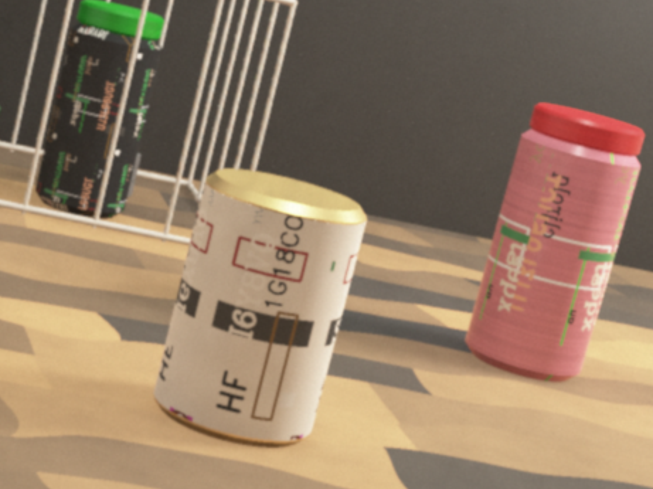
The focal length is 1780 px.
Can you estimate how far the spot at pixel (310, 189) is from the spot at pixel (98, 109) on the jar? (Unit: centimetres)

38

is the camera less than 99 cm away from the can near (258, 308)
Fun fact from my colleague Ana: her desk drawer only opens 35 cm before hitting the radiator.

yes

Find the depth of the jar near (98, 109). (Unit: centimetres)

116

